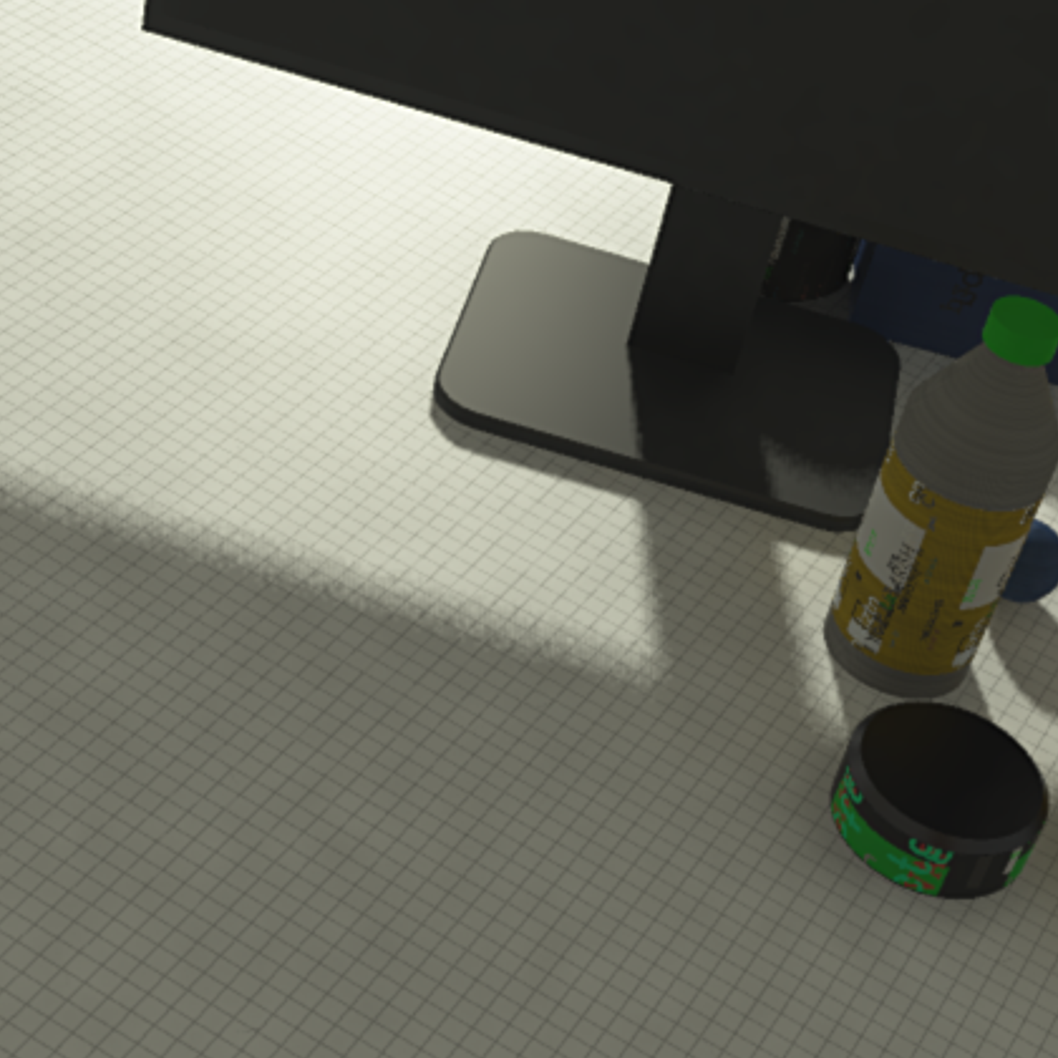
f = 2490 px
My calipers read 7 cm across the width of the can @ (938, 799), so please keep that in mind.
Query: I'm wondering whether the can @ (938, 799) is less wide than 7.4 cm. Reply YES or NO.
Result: YES
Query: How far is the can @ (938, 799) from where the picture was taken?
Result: around 85.5 cm
